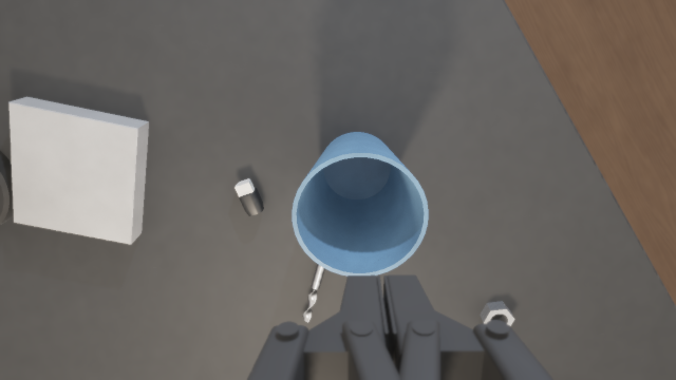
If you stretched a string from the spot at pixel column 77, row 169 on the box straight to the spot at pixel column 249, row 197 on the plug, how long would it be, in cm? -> The vector from the spot at pixel column 77, row 169 on the box to the spot at pixel column 249, row 197 on the plug has a length of 14.3 cm.
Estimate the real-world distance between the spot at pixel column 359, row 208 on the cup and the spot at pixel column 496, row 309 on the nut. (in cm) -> The vector from the spot at pixel column 359, row 208 on the cup to the spot at pixel column 496, row 309 on the nut has a length of 16.9 cm.
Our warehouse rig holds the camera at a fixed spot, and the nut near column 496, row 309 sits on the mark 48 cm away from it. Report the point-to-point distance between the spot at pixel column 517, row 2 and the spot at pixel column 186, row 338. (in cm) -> Measured in 3D, the distance from the spot at pixel column 517, row 2 to the spot at pixel column 186, row 338 is 118.8 cm.
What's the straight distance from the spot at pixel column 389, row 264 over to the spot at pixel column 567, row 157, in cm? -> A straight line from the spot at pixel column 389, row 264 to the spot at pixel column 567, row 157 would be 20.7 cm long.
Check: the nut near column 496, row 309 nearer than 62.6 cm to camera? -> Yes.
